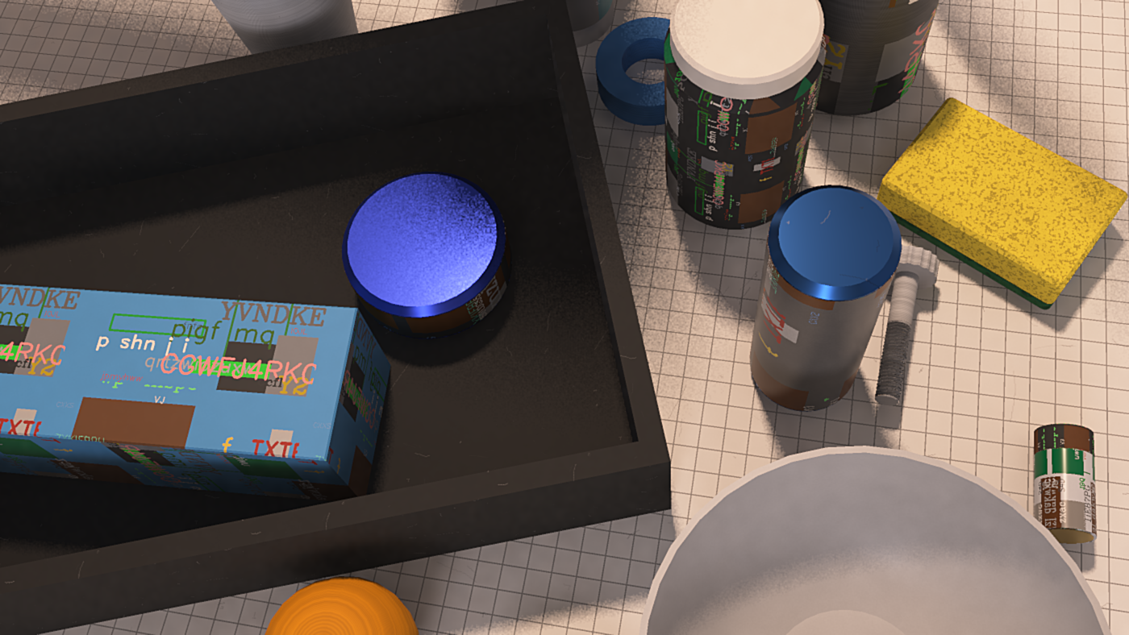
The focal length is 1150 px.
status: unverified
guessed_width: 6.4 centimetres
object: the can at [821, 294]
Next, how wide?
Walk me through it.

Distance ≈ 47.9 cm
Opposite edges: (761, 275), (877, 319)
Size in the image = √((877 − 761)² + (319 − 275)²) = 124 px
True size = distance × size in the image / focal length = 47.9 × 124 / 1150 = 5.2 cm
